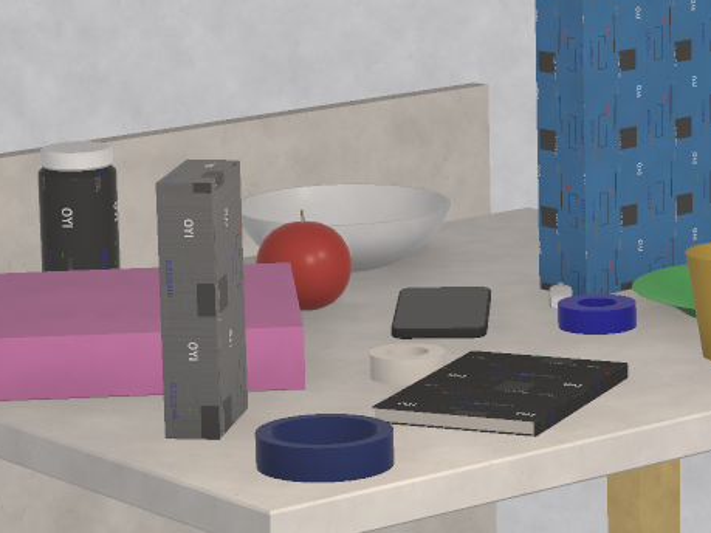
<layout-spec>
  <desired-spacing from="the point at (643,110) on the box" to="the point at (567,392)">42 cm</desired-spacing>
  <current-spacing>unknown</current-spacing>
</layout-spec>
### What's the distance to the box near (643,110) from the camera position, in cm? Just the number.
306

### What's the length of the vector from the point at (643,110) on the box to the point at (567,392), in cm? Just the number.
44

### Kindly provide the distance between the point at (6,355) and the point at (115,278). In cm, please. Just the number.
21

